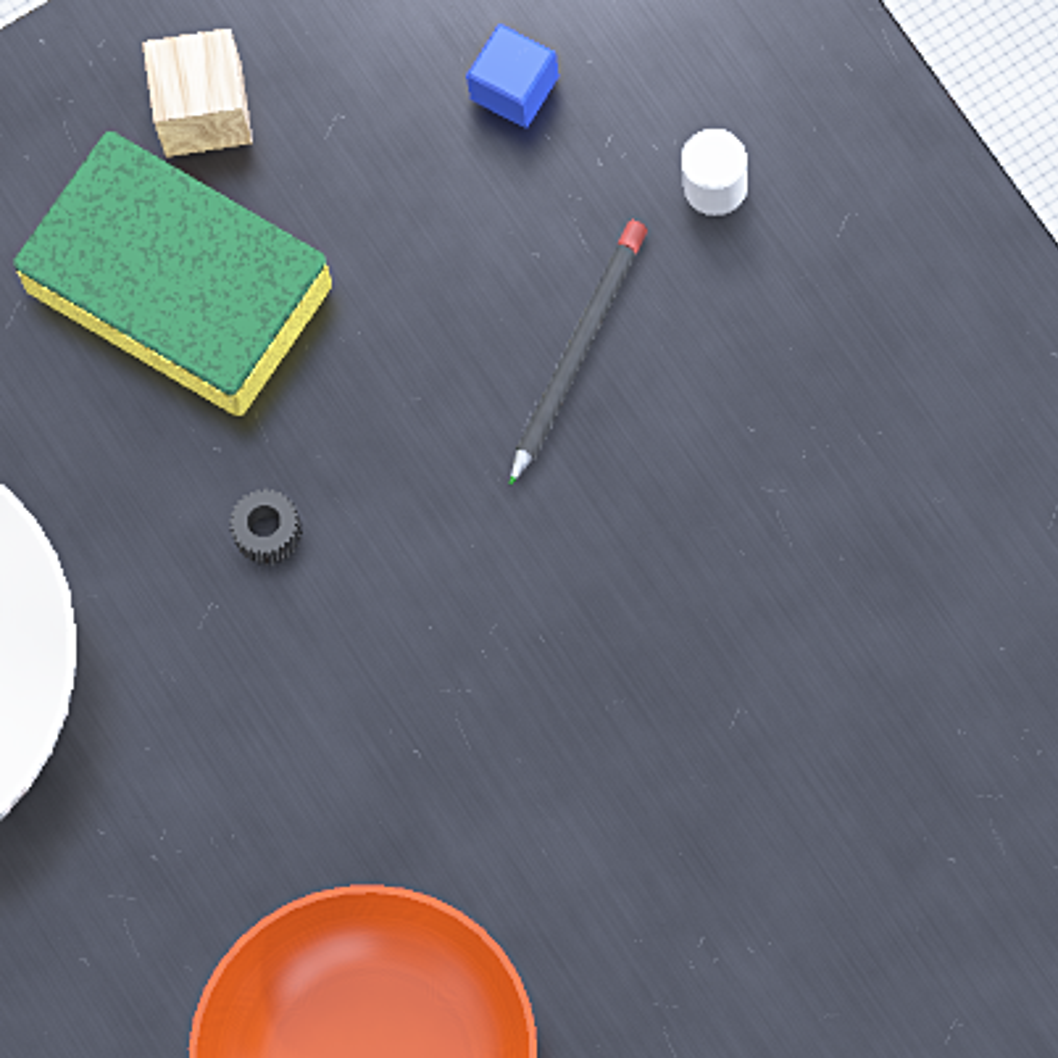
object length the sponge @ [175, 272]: 0.12 metres
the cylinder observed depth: 1.92 metres
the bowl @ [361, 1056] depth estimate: 1.84 metres
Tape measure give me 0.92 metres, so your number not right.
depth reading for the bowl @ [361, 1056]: 0.92 metres
